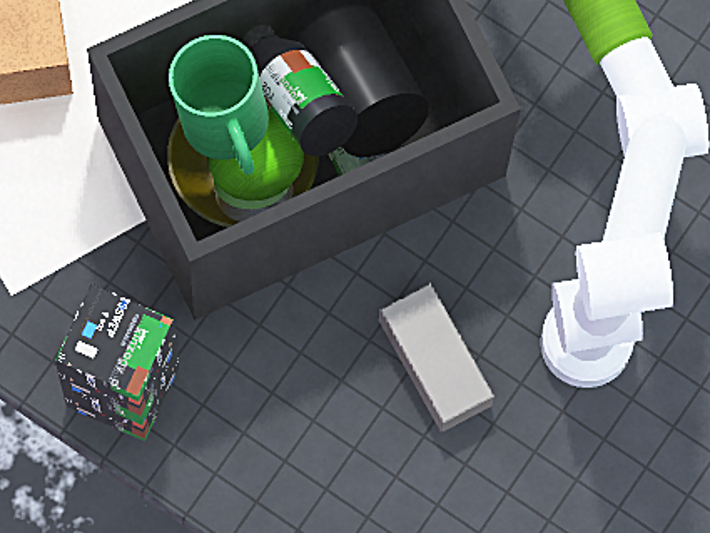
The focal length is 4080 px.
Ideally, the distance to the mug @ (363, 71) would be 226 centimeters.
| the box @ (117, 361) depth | 332 centimeters. |
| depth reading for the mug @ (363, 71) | 341 centimeters. |
